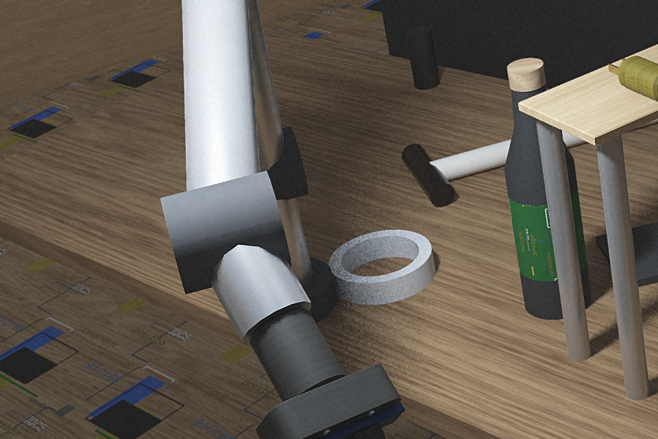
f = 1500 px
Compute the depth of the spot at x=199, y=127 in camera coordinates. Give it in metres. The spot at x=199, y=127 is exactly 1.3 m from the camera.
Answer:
1.3 m
